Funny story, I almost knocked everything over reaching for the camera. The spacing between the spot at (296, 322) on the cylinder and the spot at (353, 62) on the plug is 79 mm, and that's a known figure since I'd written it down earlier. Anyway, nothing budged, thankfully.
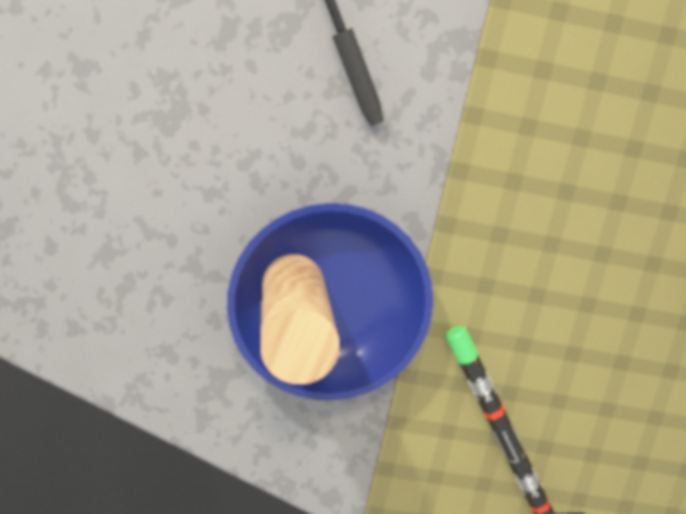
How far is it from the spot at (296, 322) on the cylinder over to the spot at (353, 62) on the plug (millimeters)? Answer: 79 mm.
